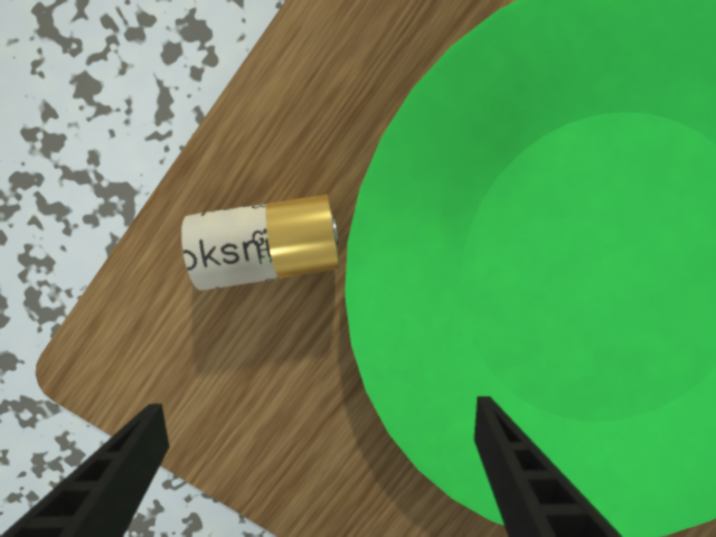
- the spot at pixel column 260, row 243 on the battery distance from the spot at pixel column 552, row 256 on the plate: 0.139 m
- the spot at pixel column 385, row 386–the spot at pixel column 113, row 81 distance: 0.183 m
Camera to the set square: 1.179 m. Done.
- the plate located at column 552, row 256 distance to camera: 0.227 m
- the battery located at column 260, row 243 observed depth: 0.188 m
